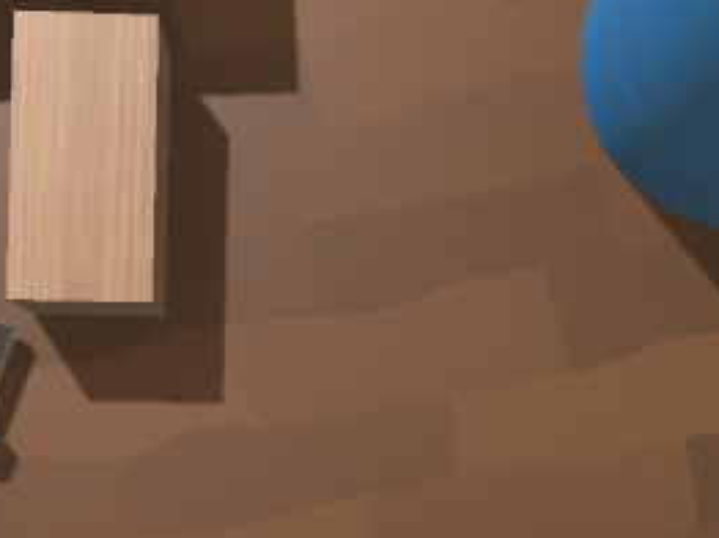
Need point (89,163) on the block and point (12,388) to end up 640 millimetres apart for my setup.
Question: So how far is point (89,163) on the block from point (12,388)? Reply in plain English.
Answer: Point (89,163) on the block and point (12,388) are 55 millimetres apart.

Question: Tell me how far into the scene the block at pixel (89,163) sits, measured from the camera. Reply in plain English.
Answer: The depth at the block at pixel (89,163) is 250 millimetres.

